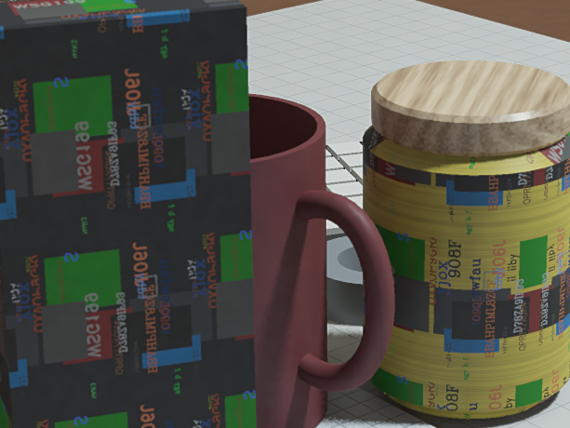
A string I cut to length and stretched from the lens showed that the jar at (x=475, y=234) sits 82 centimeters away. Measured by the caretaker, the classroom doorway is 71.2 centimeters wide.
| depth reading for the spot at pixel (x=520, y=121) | 80.9 centimeters |
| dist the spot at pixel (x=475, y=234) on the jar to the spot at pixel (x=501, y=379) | 7.2 centimeters |
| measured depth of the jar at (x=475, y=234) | 82 centimeters |
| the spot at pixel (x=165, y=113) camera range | 67.1 centimeters |
